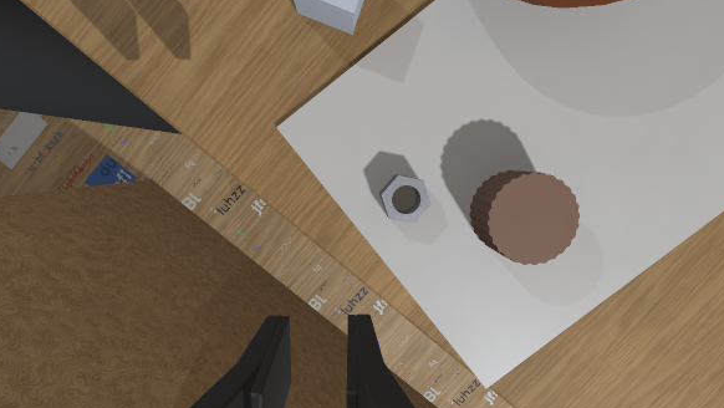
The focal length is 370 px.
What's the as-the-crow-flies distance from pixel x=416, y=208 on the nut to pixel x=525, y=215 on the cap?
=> Around 5.9 cm, point to point.
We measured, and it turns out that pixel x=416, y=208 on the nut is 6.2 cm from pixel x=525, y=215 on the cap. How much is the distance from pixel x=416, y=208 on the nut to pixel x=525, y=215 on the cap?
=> You said it's 6.2 cm.
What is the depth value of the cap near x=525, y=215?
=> 20.9 cm from the camera.
